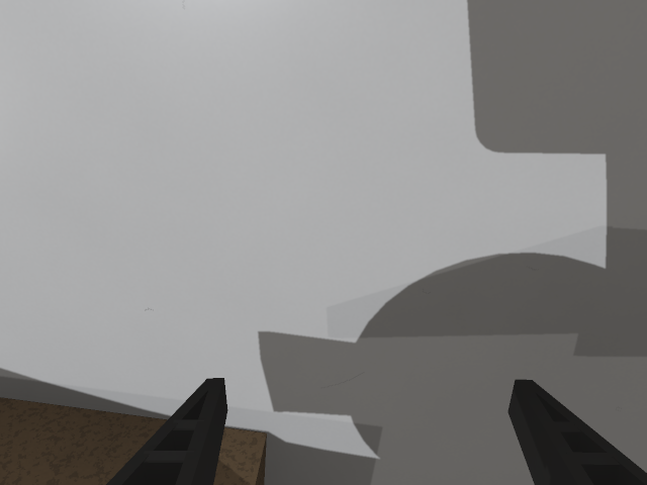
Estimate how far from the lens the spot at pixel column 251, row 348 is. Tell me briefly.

Depth: 13 centimeters.

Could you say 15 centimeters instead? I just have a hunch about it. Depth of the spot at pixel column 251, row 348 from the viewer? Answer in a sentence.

The spot at pixel column 251, row 348 sits about 13 centimeters away.

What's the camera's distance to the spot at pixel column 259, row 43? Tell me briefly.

Estimated at 9 centimeters.

